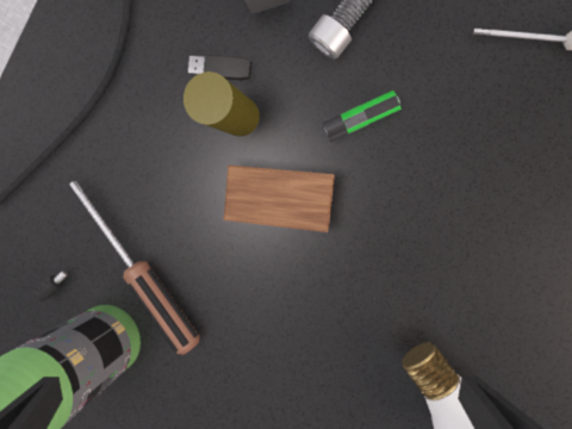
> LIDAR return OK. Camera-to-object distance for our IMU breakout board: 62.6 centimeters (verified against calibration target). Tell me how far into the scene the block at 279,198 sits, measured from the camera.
27.5 centimeters
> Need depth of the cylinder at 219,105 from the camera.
22.6 centimeters
